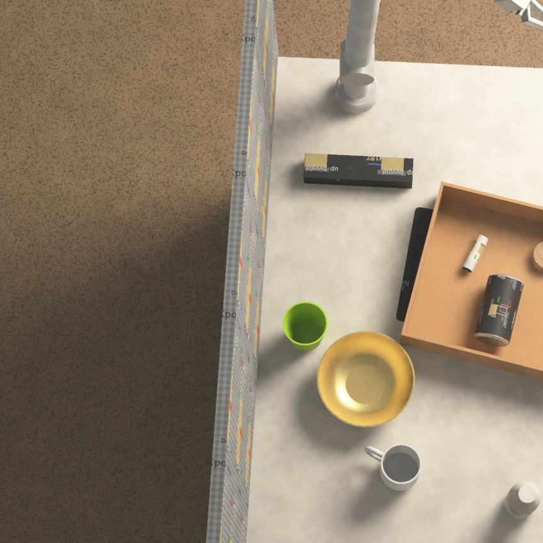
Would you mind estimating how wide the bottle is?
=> 6 cm, roughly.
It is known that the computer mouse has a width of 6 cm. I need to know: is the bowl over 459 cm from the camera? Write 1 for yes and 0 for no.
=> 0
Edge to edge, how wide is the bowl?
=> Probably around 17 cm.
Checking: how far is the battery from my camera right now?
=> 295 cm.
